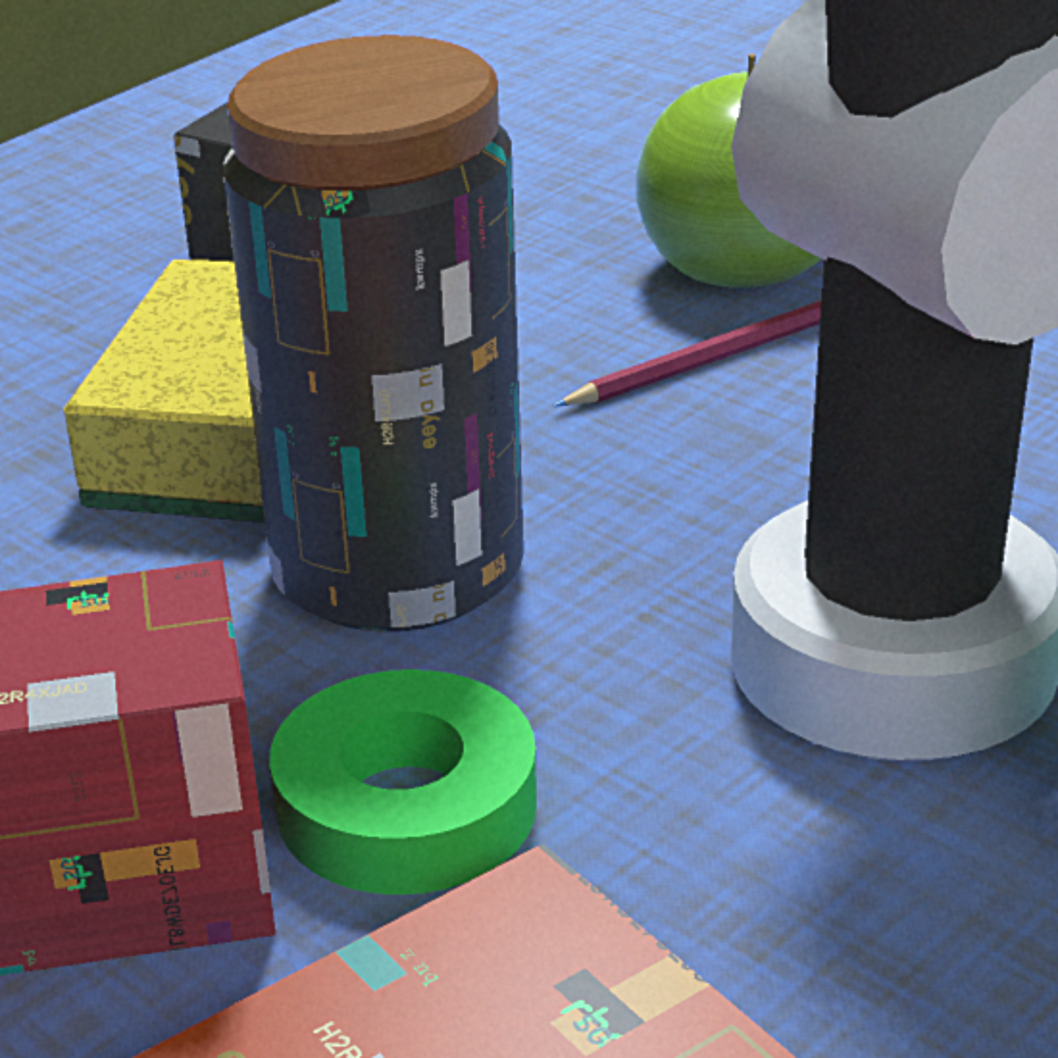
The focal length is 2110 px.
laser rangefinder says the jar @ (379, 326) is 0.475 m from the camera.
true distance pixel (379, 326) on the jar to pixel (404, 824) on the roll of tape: 0.114 m
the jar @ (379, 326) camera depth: 0.475 m
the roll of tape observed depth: 0.449 m
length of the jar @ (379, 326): 0.141 m
